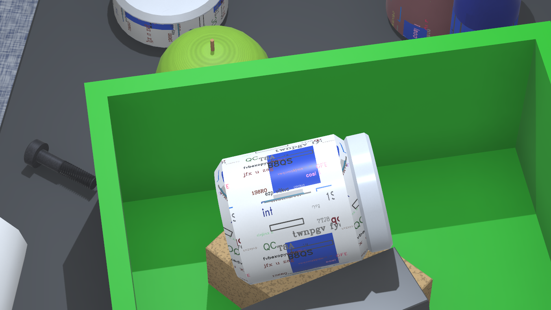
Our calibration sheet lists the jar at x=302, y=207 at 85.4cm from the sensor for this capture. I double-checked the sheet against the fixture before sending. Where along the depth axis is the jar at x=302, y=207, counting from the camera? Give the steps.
Distance = 85.4 cm, as given
No estimate is needed, so the answer is 85.4 cm.
